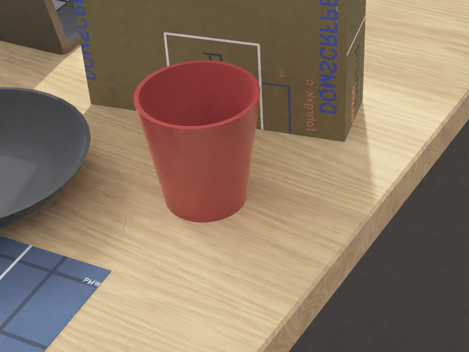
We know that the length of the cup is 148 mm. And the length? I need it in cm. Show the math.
True size ~ 14.8 cm (given)
So the length is 14.8 cm.
